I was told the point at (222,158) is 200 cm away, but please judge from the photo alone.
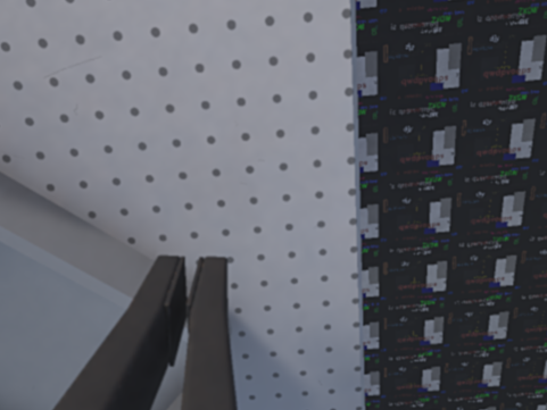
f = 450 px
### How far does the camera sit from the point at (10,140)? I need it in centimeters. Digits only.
16.2

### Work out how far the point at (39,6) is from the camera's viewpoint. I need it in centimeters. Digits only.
14.5

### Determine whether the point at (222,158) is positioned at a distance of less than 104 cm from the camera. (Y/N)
Y

